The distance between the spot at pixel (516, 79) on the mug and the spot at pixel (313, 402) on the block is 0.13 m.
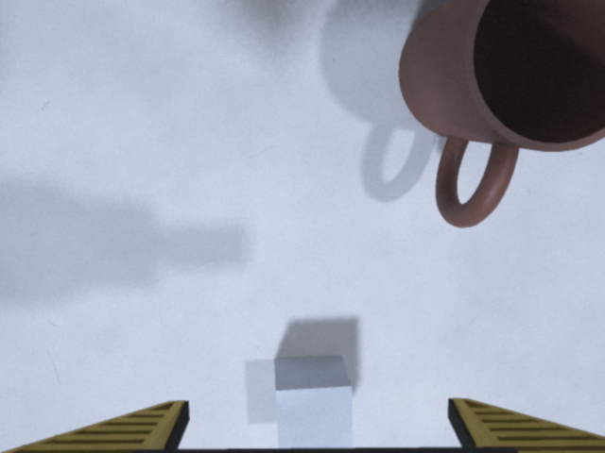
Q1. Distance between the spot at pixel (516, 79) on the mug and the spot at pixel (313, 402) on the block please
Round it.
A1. 0.13 m

